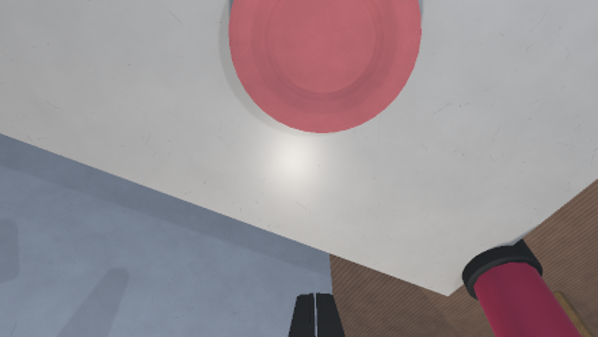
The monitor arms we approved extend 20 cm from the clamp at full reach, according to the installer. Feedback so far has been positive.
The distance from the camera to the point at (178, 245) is 68.1 cm.
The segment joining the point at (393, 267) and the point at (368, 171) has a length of 15.2 cm.
